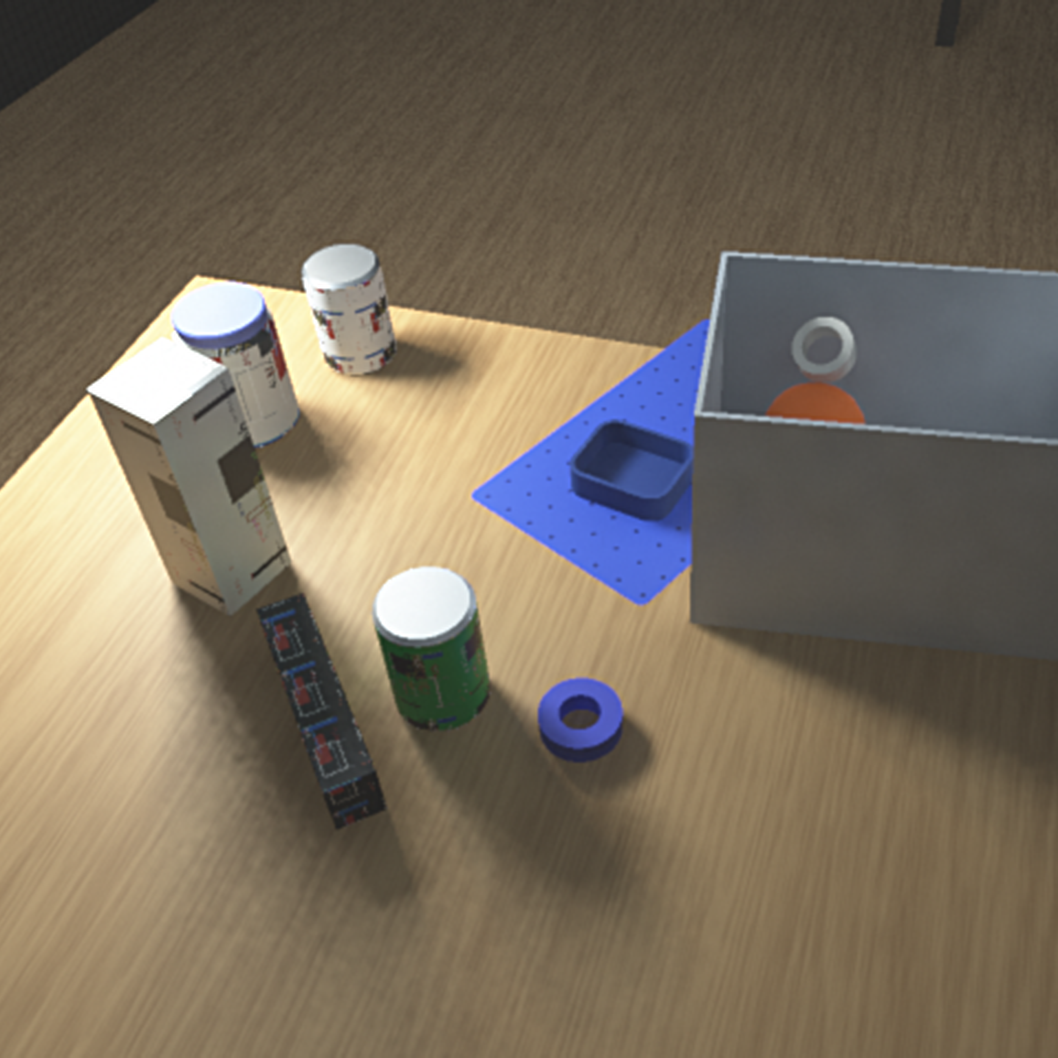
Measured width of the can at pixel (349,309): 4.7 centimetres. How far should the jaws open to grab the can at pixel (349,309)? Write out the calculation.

True span = 4.7 cm (from the question)
So the width is 4.7 cm.
